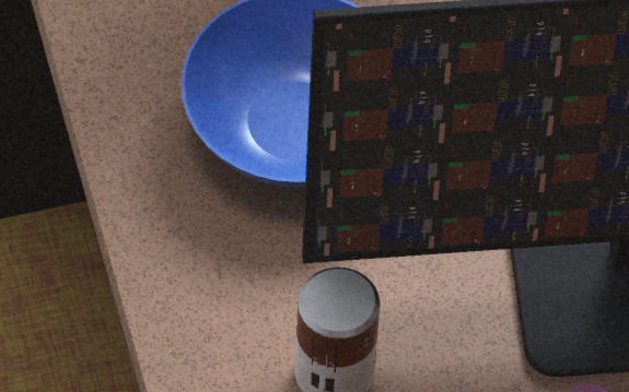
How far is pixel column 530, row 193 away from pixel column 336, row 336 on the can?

0.19 meters

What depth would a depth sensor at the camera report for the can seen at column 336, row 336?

3.43 meters

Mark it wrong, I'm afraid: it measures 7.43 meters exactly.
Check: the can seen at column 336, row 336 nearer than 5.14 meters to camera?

no

